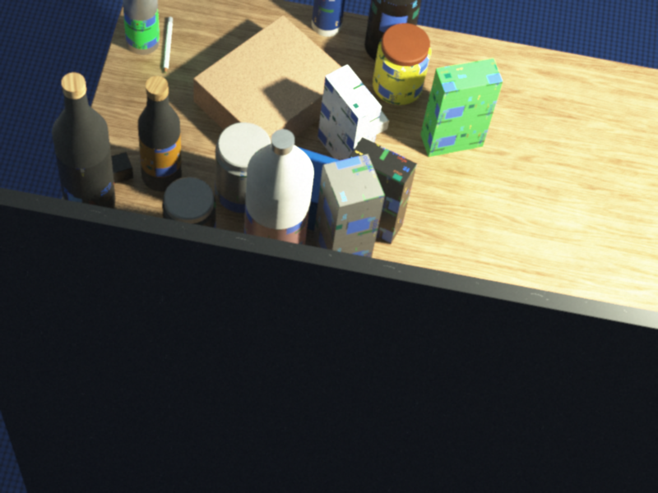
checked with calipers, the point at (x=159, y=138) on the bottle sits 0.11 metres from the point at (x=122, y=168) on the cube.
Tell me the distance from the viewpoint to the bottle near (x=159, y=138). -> Depth: 1.75 metres.
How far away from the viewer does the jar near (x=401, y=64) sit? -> 1.87 metres.
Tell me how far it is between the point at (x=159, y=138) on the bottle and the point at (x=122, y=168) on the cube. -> Straight line: 0.11 metres.
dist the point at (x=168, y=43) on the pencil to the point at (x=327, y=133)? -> 0.27 metres
